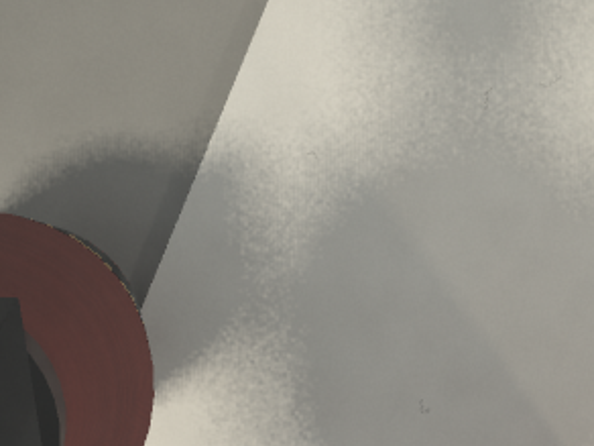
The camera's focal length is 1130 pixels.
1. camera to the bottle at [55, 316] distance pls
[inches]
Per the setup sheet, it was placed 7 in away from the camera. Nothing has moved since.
Depth: 7 in.
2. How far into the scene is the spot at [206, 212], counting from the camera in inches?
The depth is 12.8 in.
